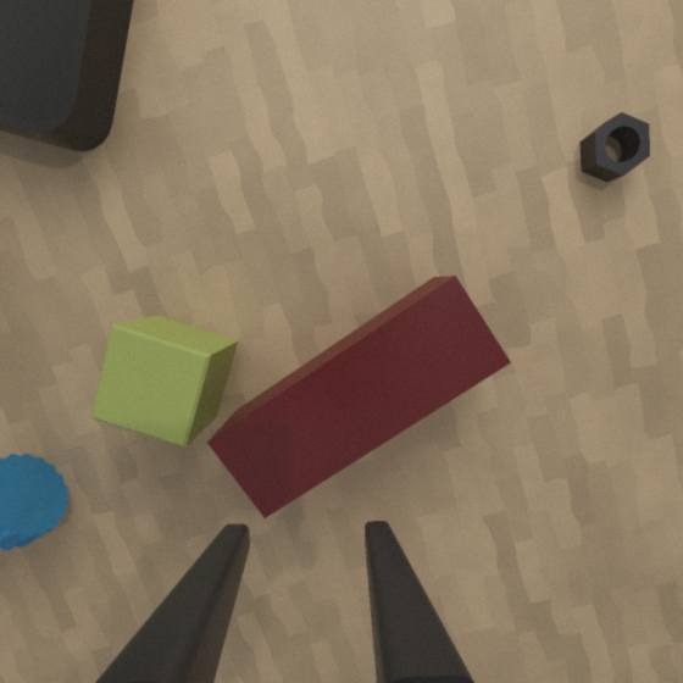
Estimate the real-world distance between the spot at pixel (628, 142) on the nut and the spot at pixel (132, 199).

I'd say 0.26 m.

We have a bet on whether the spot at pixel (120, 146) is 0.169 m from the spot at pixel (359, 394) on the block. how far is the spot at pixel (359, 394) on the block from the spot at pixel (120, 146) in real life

approx 0.182 m

